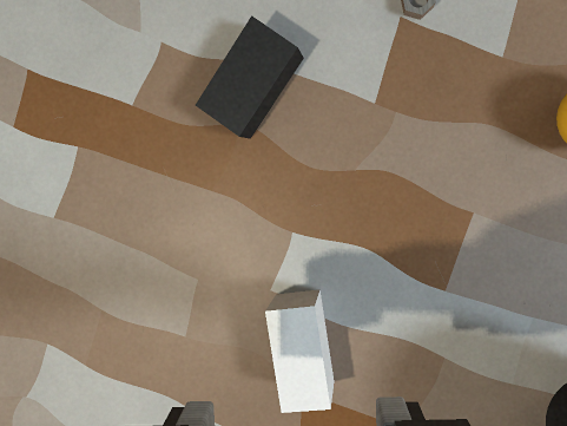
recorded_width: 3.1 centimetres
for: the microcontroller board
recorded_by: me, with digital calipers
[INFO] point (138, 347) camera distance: 28.3 centimetres.
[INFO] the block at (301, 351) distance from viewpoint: 23.3 centimetres.
